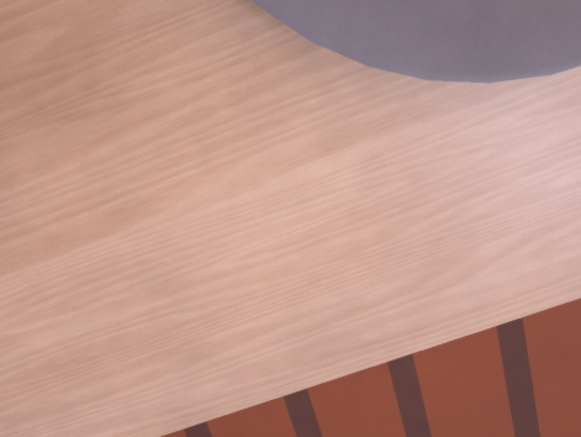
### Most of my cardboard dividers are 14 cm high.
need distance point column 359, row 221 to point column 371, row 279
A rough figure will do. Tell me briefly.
2 cm

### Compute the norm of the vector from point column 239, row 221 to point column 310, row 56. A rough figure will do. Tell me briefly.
Roughly 6 cm.

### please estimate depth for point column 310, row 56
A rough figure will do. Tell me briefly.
It's about 17 cm away.

